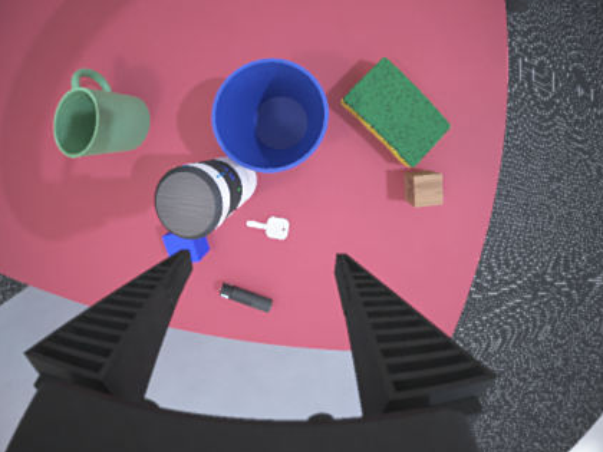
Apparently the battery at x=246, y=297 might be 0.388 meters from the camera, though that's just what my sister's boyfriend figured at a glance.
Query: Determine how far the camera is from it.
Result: 0.333 meters, roughly.
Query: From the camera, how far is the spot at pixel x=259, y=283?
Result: Close to 0.346 meters.
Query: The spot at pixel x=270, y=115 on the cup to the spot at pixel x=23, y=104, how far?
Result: Estimated: 0.429 meters.
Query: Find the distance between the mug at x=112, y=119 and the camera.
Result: Depth: 0.221 meters.
